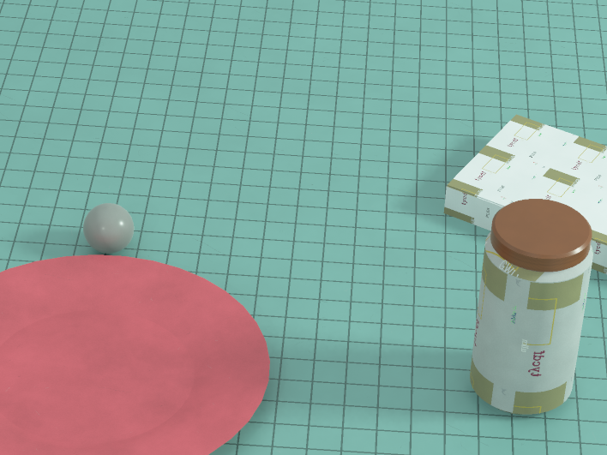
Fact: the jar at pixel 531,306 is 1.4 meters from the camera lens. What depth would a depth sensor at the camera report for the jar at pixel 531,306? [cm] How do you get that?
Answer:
Depth = 140.0 cm (given)
Answer: 140.0 cm
